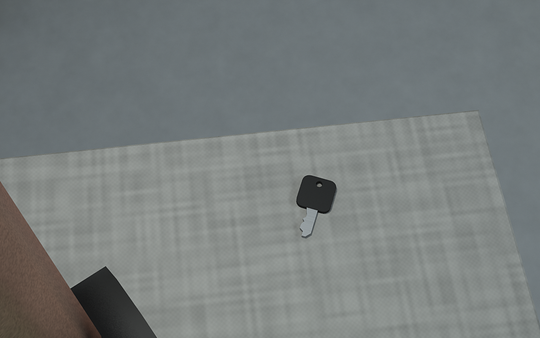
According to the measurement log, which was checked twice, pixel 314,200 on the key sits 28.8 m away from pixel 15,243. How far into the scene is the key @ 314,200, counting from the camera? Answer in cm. approx. 48 centimeters
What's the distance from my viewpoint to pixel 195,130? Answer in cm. approx. 148.5 centimeters
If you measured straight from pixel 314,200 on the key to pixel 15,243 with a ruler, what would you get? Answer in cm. Roughly 28.8 centimeters. The 28.8 m figure must have the wrong number or unit.
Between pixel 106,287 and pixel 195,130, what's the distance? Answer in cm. approx. 119.9 centimeters
